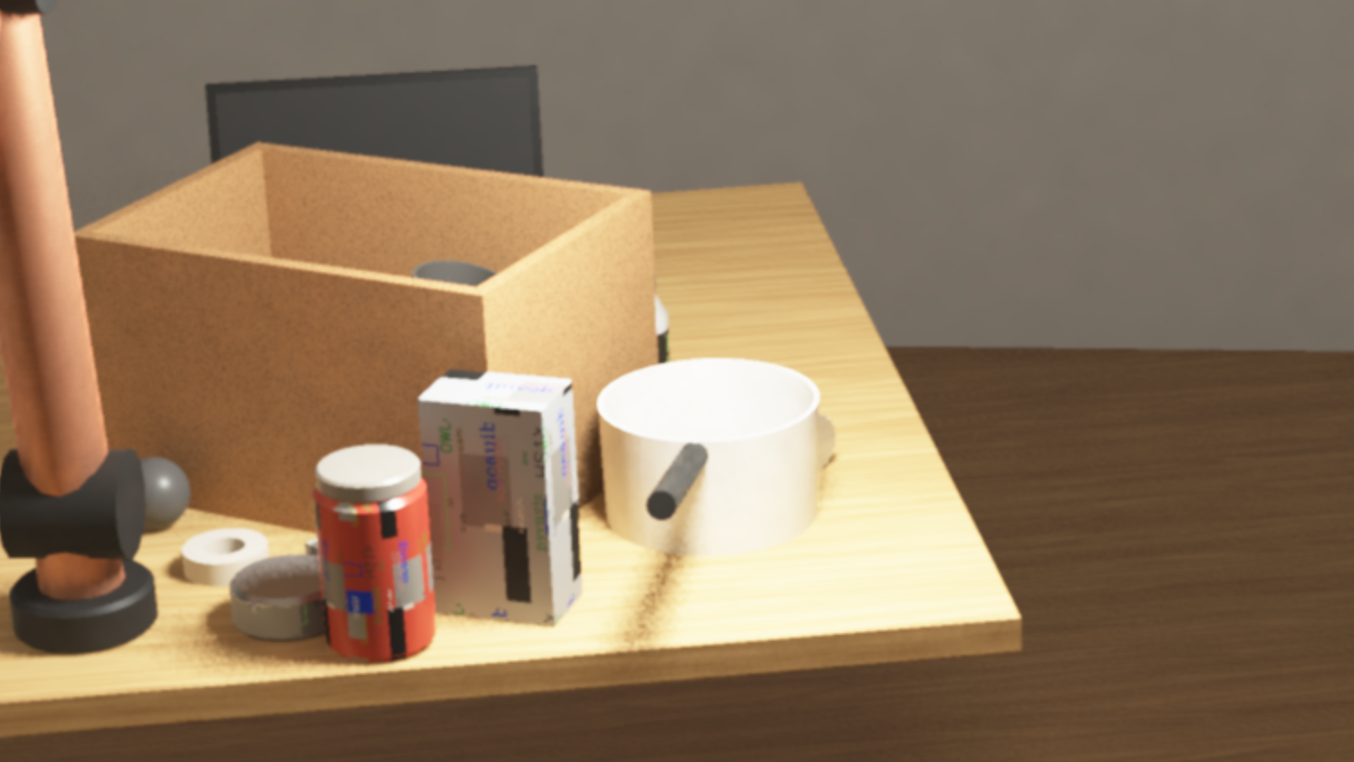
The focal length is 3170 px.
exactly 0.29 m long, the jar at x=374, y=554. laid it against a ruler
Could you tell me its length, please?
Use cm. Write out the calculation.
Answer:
Real size ~ 29.0 cm (given)
No estimate is needed, so the answer is 29.0 cm.
